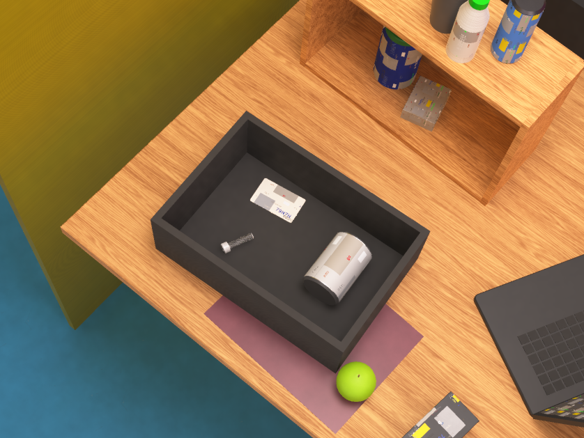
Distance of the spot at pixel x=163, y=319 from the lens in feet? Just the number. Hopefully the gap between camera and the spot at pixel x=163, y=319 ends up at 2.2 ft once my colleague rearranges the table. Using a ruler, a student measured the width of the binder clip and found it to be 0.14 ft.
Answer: 7.9
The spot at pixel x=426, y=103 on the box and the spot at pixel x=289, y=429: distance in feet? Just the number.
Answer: 3.1
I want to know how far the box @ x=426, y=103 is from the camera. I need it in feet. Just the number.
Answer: 5.8
